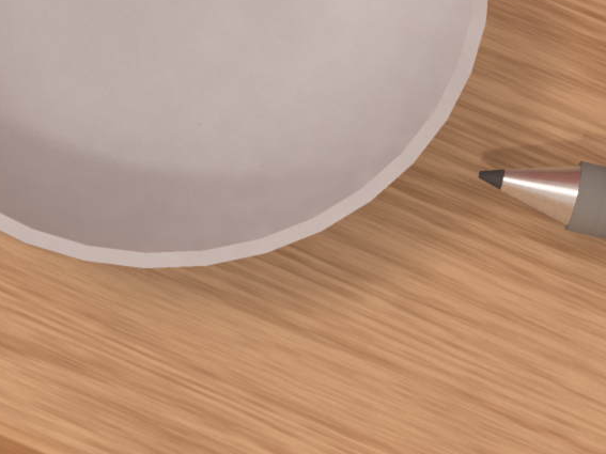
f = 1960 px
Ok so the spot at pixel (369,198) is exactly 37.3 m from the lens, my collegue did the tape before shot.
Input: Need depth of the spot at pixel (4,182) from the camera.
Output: The spot at pixel (4,182) sits about 38.6 cm away.
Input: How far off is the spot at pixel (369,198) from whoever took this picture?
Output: 37.3 m can't be right. It looks like about 37.3 cm.
